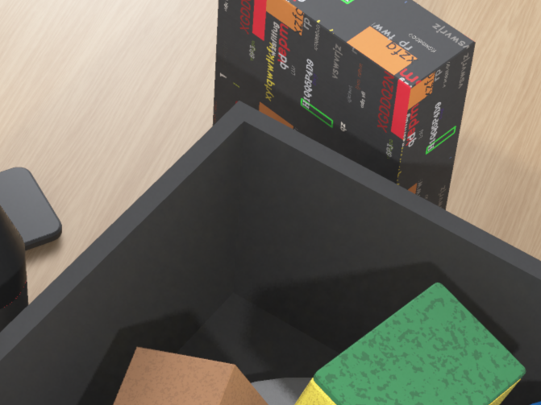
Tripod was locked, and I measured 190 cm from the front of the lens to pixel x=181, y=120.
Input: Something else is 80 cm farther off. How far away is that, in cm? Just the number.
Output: 270
